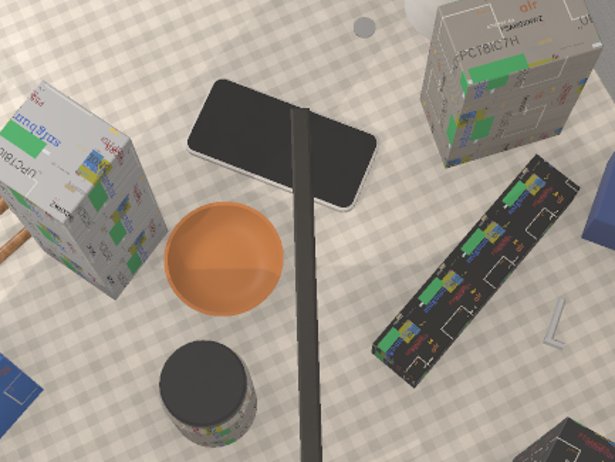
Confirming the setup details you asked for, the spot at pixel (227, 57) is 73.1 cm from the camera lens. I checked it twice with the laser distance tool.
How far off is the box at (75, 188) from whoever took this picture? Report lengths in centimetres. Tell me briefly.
Depth: 55.2 cm.
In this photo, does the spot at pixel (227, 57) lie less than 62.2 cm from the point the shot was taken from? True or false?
False
